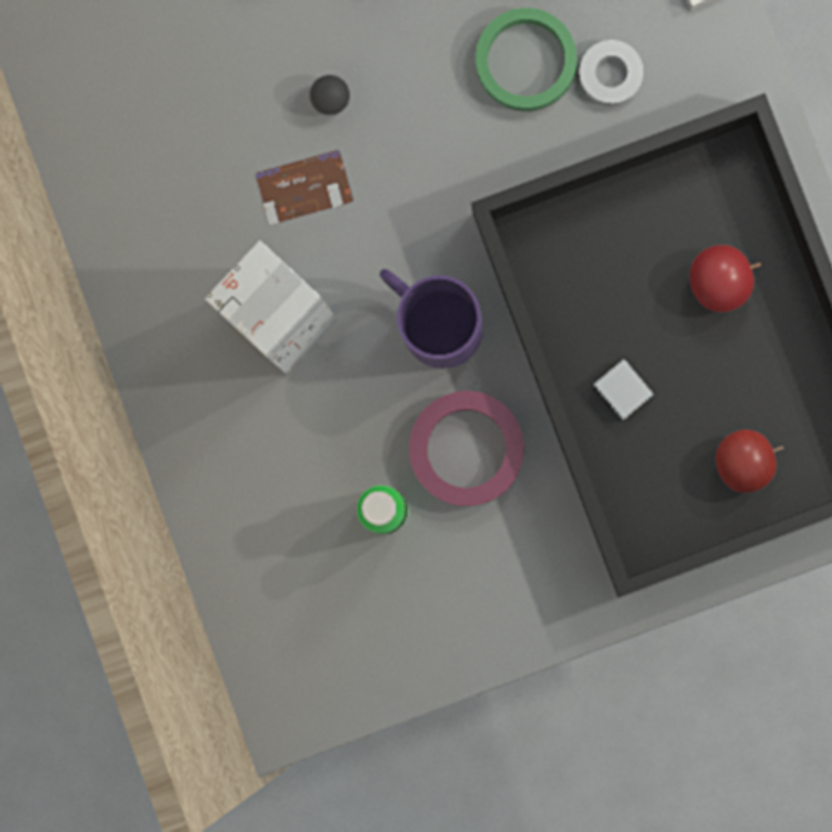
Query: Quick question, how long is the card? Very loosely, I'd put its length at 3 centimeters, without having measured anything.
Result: Around 8 centimeters.
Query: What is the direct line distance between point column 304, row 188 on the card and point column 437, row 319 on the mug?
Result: Around 18 centimeters.
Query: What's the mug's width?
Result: Around 8 centimeters.
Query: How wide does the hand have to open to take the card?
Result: Around 5 centimeters.
